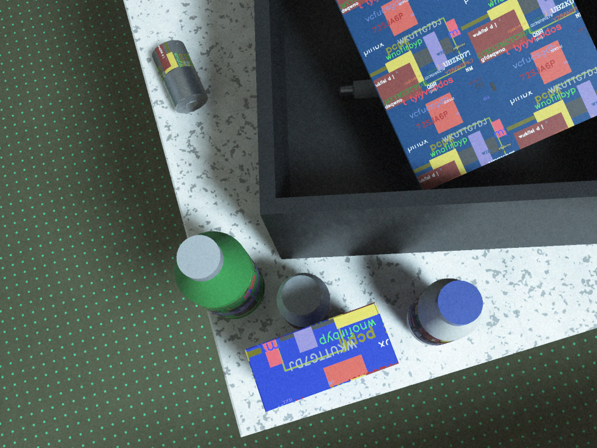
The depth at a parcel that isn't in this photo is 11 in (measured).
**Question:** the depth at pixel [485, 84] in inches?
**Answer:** 19.8 in.

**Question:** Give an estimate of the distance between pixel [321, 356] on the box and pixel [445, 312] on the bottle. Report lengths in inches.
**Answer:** 3.8 in.

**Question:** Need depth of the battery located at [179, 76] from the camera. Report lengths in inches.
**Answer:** 24.4 in.

